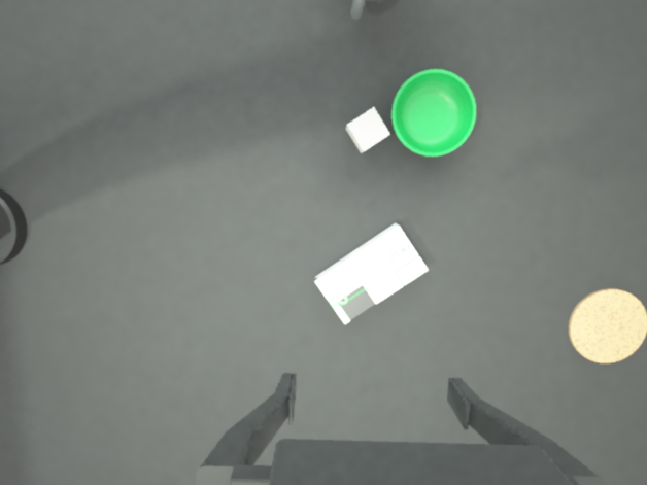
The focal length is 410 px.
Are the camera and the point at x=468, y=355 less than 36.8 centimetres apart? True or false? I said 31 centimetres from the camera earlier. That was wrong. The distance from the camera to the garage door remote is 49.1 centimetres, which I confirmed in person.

False.

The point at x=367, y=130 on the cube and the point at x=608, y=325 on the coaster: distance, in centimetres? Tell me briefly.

Around 35 centimetres, point to point.

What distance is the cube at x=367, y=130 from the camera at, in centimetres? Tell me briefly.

Roughly 41 centimetres from the viewpoint.

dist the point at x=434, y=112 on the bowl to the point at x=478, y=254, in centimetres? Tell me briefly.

16.2 centimetres

